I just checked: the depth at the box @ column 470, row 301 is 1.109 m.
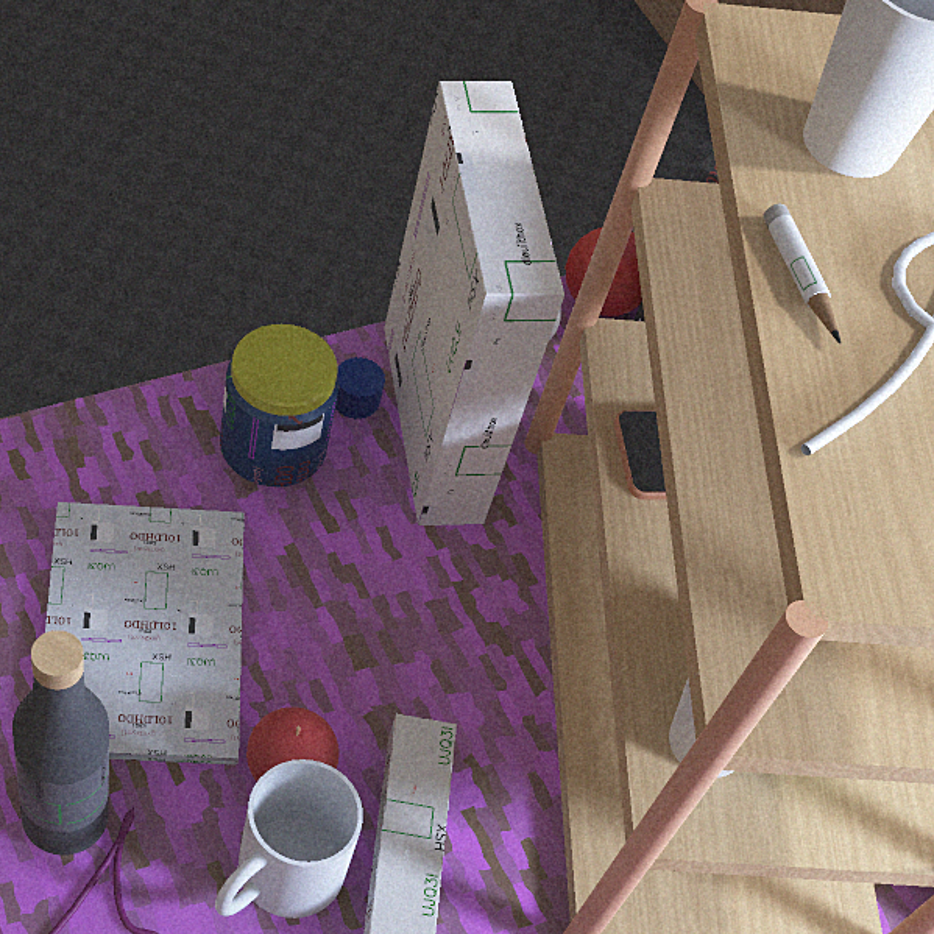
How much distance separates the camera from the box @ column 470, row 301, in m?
Based on your figure, 1.109 m.
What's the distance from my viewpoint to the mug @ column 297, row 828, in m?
Depth: 1.146 m.
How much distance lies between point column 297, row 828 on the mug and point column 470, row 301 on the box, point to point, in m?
Straight line: 0.382 m.
